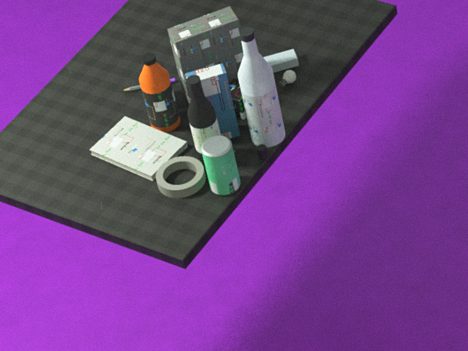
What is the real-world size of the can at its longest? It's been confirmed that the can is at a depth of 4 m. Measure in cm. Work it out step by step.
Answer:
Distance ≈ 400.0 cm (as stated)
Opposite edges: (213, 136), (227, 193)
Apparent size = √((227 - 213)² + (193 - 136)²) = 59 px
Focal length ≈ 1880 px
Real size = distance · apparent size / focal length = 400.0 · 59 / 1880 = 12.6 cm
